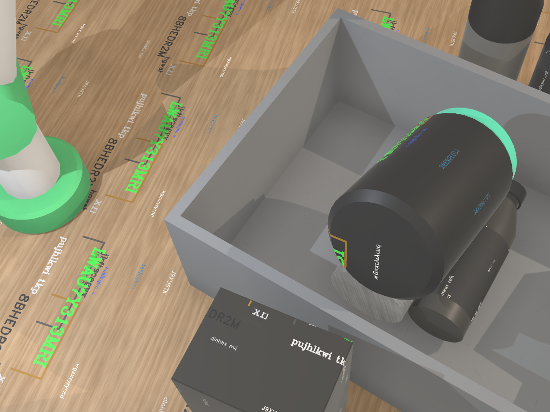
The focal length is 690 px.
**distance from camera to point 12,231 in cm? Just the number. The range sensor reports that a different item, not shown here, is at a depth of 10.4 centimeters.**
66.5

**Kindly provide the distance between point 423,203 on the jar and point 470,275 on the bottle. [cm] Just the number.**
14.8

